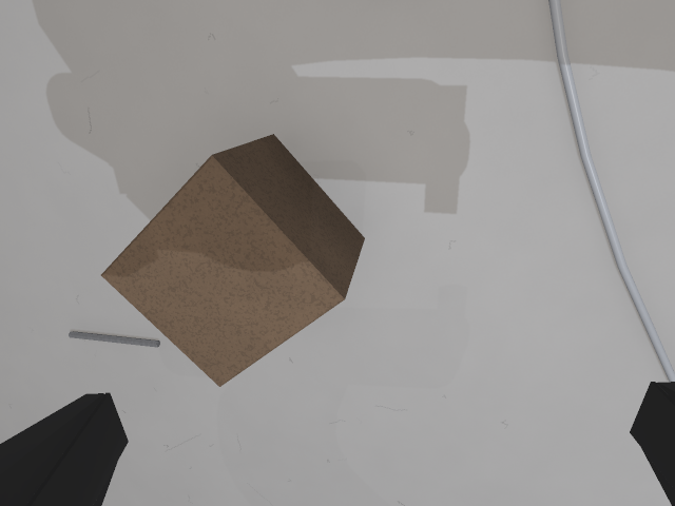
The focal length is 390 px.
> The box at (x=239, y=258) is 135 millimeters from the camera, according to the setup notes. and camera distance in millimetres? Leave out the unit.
135
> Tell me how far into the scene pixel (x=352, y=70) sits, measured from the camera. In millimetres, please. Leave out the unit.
162
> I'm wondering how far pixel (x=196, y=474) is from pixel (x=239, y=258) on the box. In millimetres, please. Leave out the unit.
228
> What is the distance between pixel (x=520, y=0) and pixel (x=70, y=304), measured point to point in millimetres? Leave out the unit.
280
